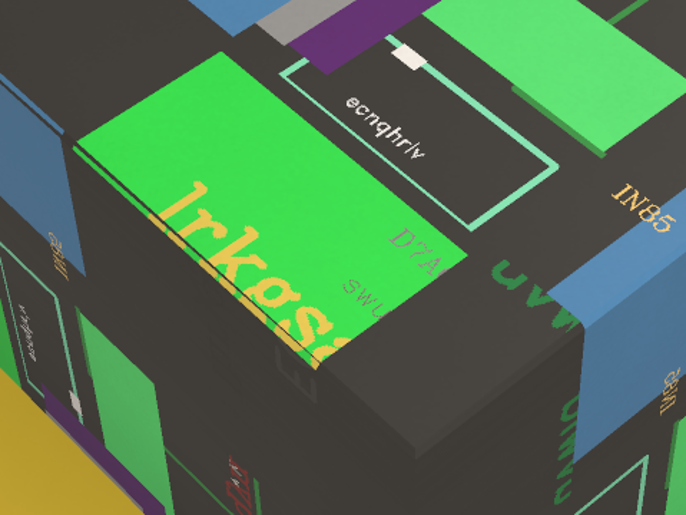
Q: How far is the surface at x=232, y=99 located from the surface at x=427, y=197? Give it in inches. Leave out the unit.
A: 1.2
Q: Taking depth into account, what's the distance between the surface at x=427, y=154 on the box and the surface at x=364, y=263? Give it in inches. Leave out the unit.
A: 0.8
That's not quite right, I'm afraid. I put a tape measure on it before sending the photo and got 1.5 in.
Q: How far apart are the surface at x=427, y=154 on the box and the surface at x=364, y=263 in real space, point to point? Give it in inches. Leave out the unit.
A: 1.5
